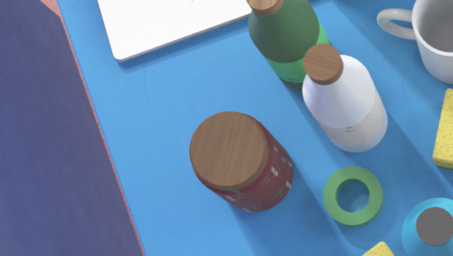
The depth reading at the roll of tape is 1241 mm.
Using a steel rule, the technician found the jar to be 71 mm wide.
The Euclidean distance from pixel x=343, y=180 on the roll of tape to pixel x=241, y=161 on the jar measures 136 mm.
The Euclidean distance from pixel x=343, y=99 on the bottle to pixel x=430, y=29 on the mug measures 203 mm.
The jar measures 71 mm across.
